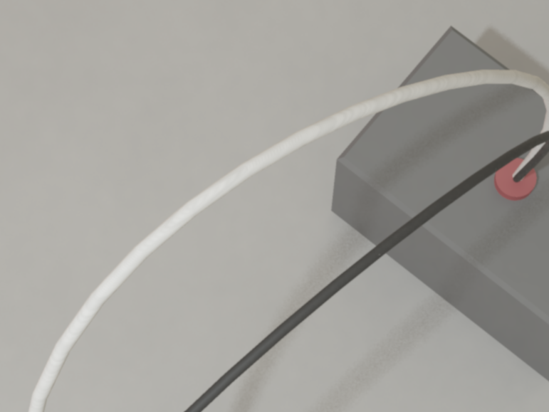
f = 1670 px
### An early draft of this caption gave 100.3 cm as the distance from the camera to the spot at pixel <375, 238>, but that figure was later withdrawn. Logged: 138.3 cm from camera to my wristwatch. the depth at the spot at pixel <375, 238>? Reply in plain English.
I'd say 72.7 cm.

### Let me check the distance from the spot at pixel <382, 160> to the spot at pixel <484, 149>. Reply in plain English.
The distance is about 4.1 cm.

